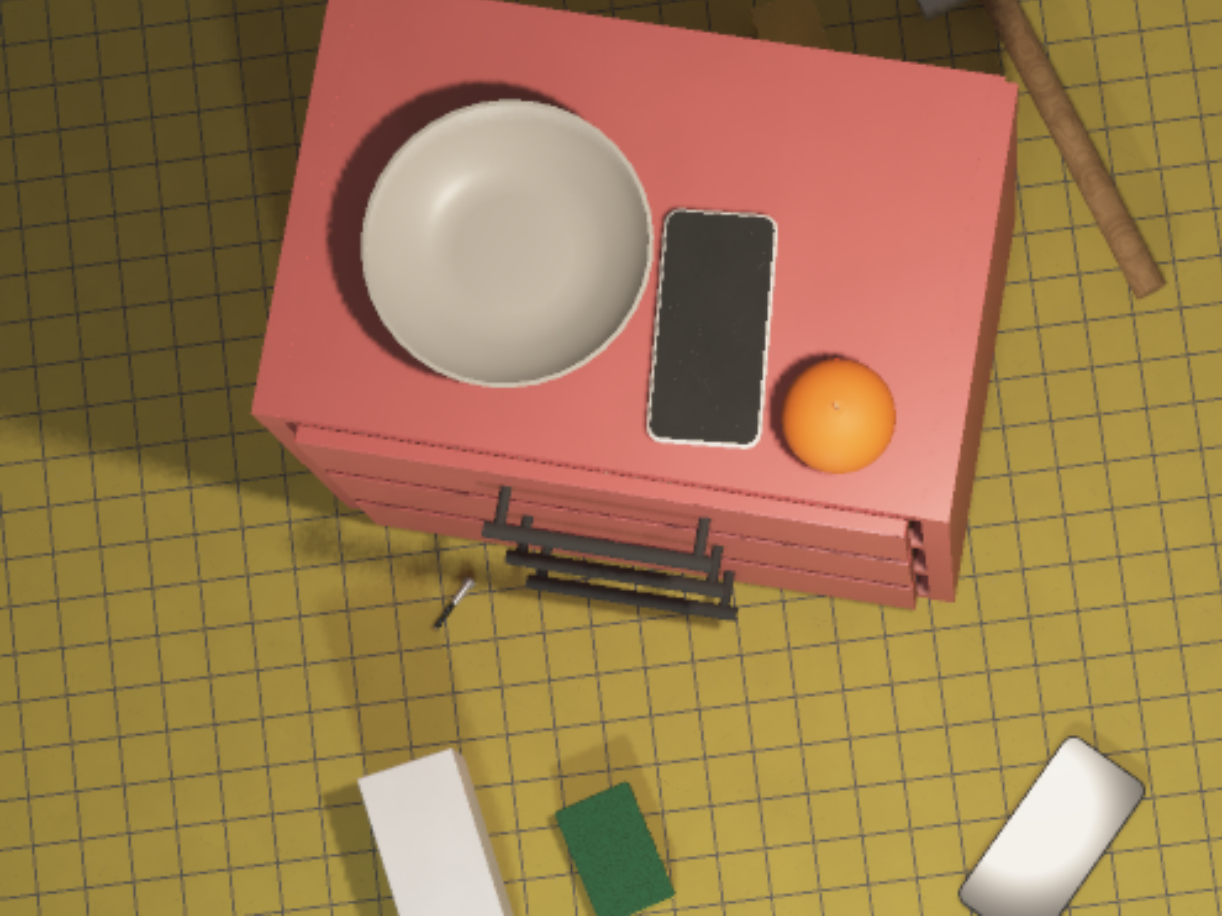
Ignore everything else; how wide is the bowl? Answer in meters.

In reality, the bowl is 0.19 m wide.

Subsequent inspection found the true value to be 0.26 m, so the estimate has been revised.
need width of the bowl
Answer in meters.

The span of the bowl from edge to edge is 0.26 m.

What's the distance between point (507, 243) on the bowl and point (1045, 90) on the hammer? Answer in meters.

Taking depth into account, point (507, 243) on the bowl and point (1045, 90) on the hammer are 0.81 m apart.

